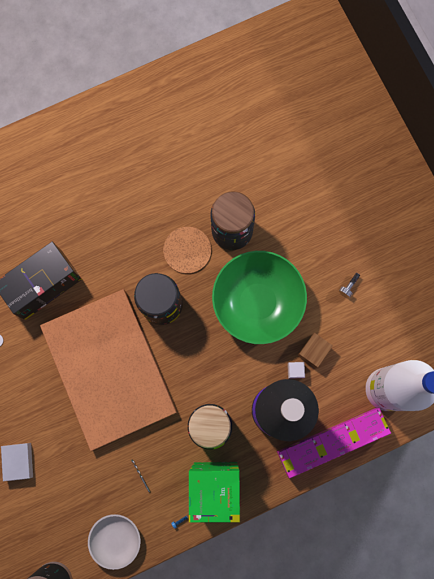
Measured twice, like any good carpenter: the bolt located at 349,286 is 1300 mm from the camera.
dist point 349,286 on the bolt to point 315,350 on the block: 135 mm
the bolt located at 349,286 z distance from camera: 1300 mm
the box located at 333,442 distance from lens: 1233 mm
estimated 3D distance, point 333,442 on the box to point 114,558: 426 mm
